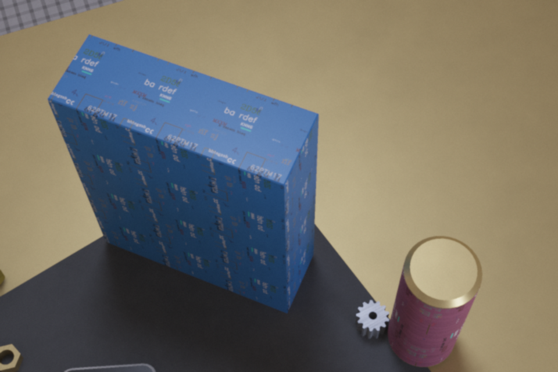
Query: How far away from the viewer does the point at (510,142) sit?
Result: 84.4 centimeters
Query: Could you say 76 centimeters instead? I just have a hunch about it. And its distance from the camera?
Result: 84.4 centimeters
